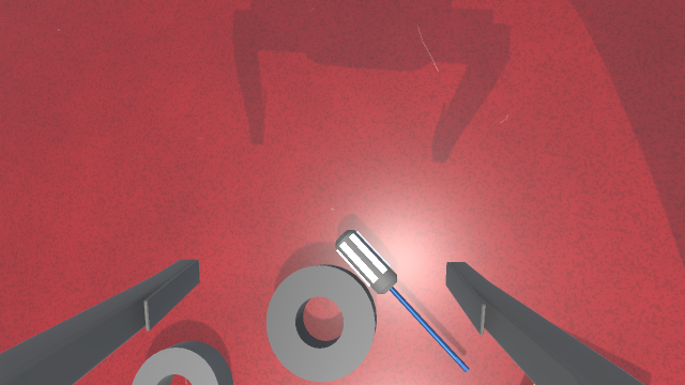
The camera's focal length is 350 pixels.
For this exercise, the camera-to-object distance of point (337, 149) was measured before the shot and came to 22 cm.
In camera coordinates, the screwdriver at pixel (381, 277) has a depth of 18.7 cm.
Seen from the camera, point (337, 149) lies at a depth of 22 cm.
